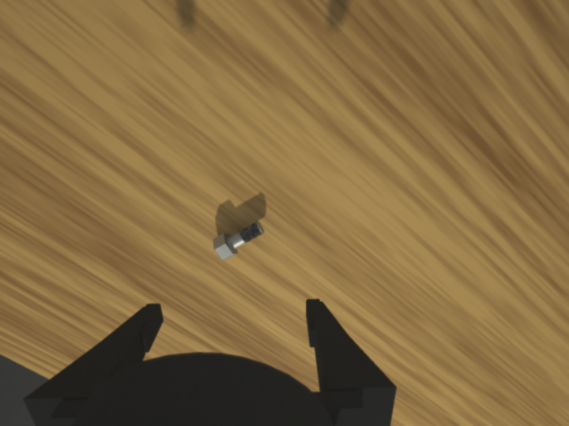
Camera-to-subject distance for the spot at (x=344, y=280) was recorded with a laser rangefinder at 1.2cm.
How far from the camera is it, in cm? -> About 24cm, going by the photo. Is 1.2cm a typo?
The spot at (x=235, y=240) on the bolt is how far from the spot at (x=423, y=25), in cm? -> 17cm
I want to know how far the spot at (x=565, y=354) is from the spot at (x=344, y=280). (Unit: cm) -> 20.5cm
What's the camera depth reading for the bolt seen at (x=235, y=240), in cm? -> 21.4cm
